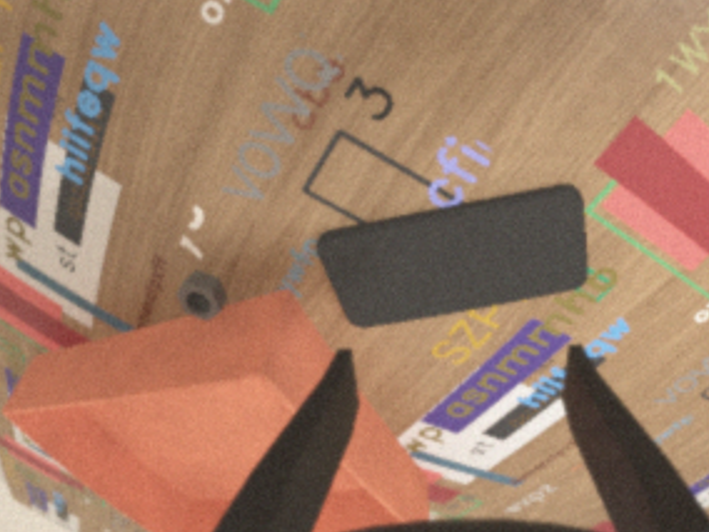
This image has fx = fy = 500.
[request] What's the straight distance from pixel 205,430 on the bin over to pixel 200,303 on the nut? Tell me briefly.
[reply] Looks like 156 mm.
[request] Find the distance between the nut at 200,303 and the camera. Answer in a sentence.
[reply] The nut at 200,303 sits about 307 mm away.
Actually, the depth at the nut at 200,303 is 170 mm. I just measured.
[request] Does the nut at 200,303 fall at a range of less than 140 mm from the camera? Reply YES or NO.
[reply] NO
